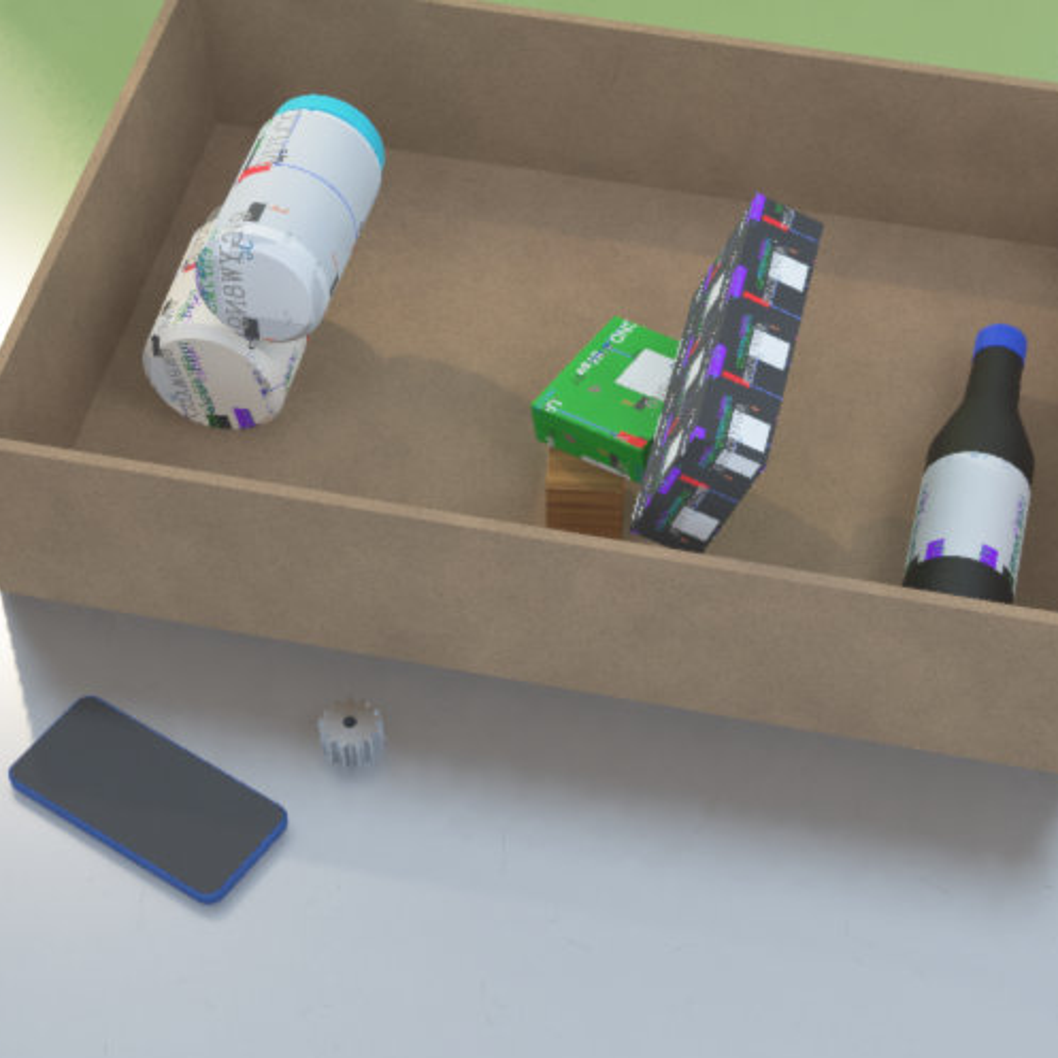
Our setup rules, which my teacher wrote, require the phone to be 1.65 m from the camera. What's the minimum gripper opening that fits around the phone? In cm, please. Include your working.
Distance from the camera ≈ 134.2 cm
Edges: (115, 851), (179, 745)
Apparent size = √((179 − 115)² + (851 − 745)²) = 124 px
Focal length ≈ 2580 px
Physical size = distance from the camera × apparent size ÷ focal length = 134.2 × 124 ÷ 2580 = 6.4 cm
